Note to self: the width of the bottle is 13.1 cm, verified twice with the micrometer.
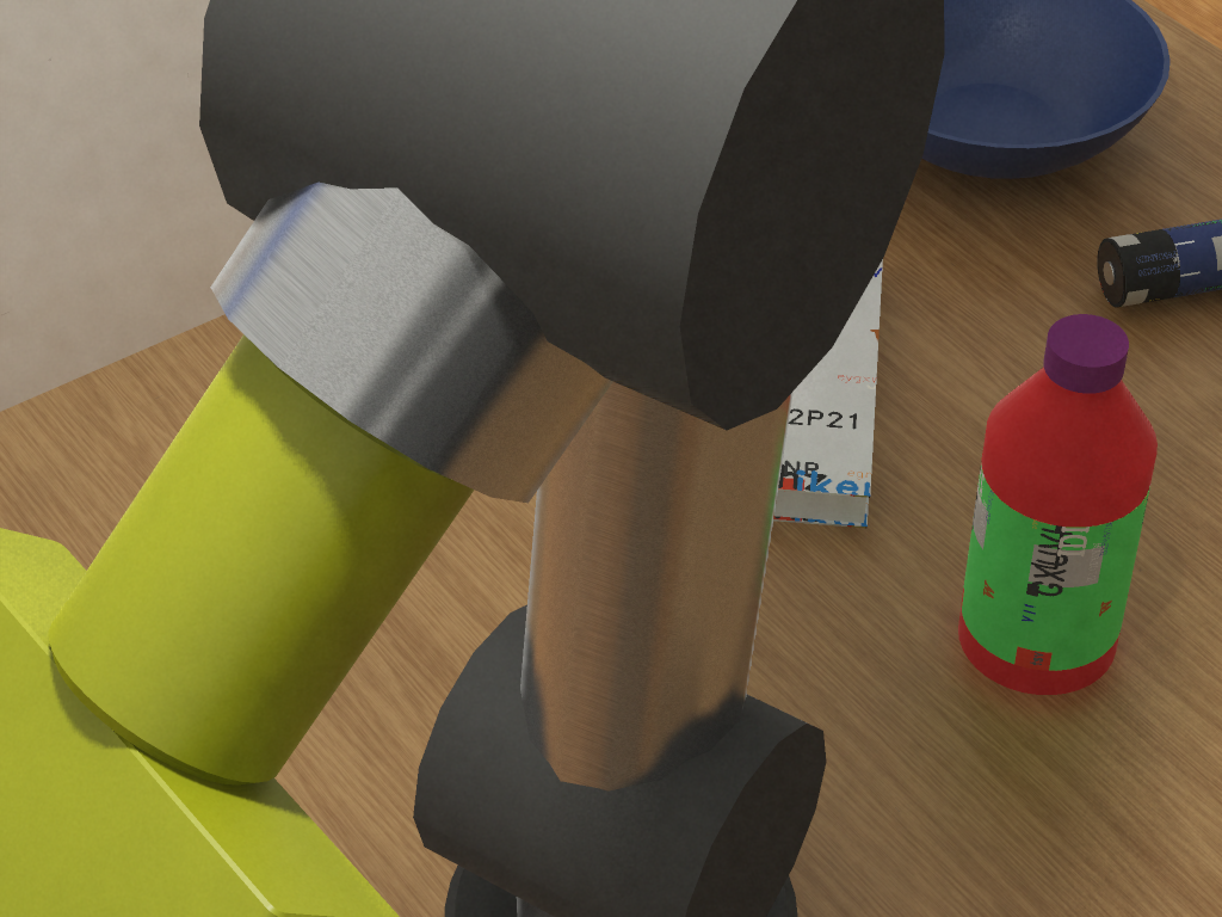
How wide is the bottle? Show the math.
Physical span = 13.1 cm (as stated)
There's nothing to calculate: the width is 13.1 cm.
